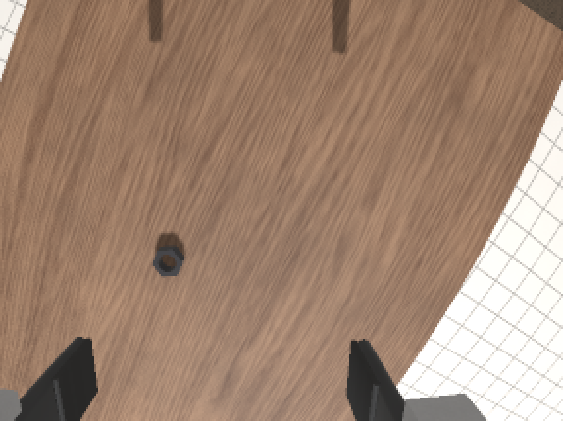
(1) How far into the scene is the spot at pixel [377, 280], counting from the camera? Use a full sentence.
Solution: The distance from the camera to the spot at pixel [377, 280] is 266mm.
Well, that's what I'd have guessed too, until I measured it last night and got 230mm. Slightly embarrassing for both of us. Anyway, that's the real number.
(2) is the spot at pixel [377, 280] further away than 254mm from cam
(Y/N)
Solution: N
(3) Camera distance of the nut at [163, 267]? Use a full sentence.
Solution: The distance from the camera to the nut at [163, 267] is 226mm.
